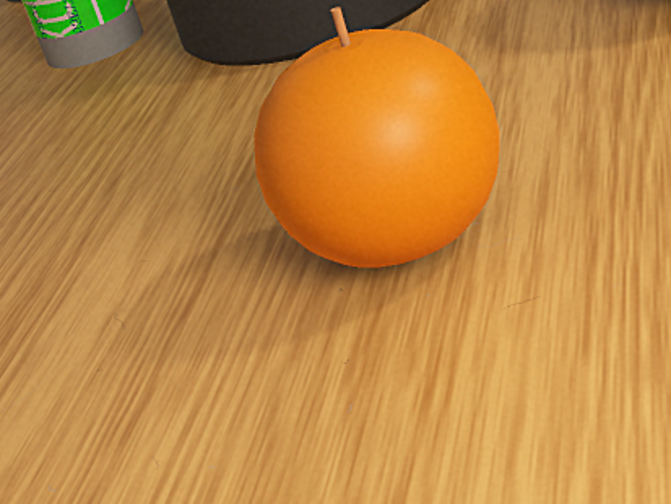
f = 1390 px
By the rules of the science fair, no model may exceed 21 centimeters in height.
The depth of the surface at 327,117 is 35.1 centimeters.
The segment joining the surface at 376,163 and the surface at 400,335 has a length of 4.4 centimeters.
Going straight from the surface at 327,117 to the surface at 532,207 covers 7.4 centimeters.
